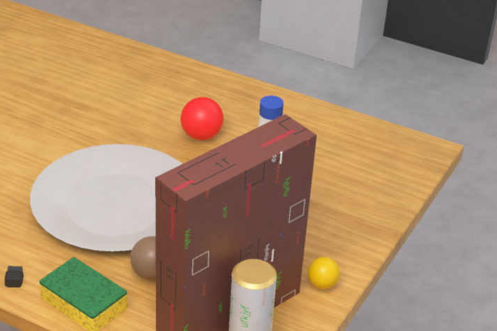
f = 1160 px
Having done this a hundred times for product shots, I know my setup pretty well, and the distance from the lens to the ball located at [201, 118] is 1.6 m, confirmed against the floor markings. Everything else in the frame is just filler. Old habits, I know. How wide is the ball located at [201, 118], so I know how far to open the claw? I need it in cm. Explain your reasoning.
Distance = 160.0 cm (as stated)
Opposite edges: (180, 118), (222, 118)
Apparent size = 222 - 180 = 42 px
True size = distance × apparent size / focal length = 160.0 × 42 / 1160 = 5.8 cm
